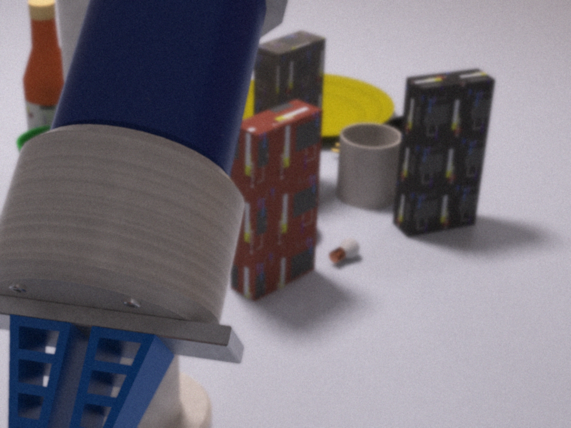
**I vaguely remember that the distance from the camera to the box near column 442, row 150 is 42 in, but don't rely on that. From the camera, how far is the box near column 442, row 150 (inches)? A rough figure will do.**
44 in

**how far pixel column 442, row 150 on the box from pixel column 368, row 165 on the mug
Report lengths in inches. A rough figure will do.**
4 in

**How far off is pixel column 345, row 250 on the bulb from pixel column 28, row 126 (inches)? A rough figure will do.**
16 in

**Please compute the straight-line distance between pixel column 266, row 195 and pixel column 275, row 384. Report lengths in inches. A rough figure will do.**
7 in

